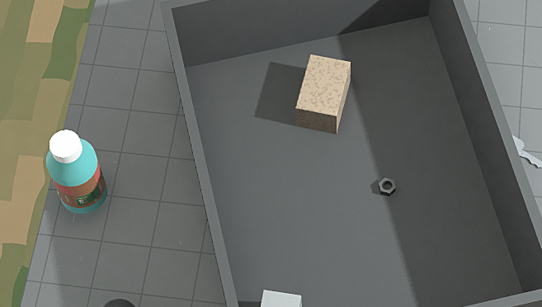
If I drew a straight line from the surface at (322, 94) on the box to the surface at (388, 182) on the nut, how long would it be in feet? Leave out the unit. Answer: 0.4
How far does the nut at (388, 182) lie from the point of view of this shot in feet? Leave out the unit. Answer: 4.3
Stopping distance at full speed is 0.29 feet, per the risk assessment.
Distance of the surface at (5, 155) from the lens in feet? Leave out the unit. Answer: 7.6
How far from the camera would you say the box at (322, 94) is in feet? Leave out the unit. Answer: 4.3
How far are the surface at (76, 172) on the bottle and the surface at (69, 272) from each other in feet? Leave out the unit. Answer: 0.4
